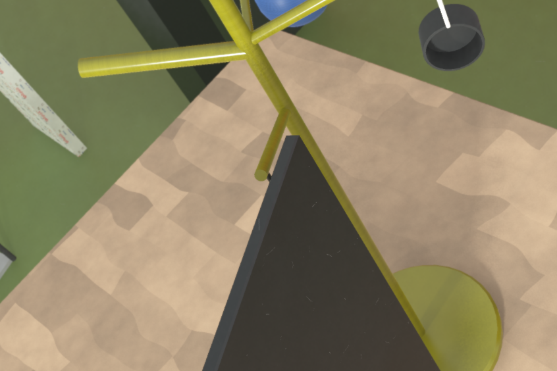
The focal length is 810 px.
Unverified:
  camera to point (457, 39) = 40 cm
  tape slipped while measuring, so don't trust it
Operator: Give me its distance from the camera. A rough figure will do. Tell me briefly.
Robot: Seen from the camera, point (457, 39) lies at a depth of 53 cm.
